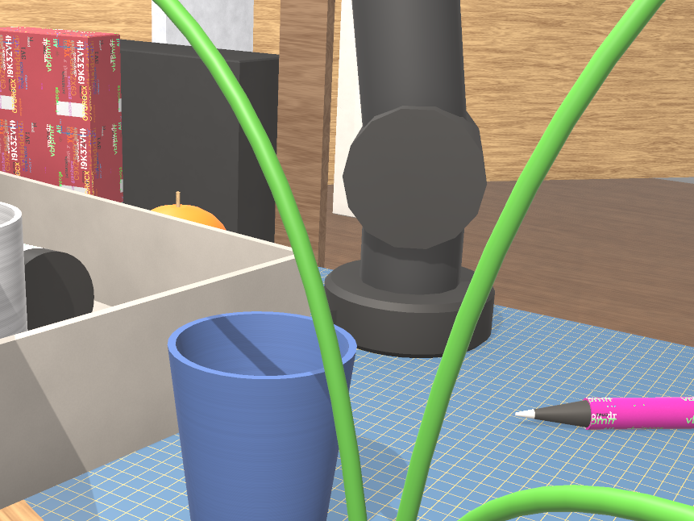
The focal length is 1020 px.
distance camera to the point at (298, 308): 574 millimetres.
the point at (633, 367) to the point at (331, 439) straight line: 313 millimetres.
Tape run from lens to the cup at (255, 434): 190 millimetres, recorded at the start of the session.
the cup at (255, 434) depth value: 190 millimetres.
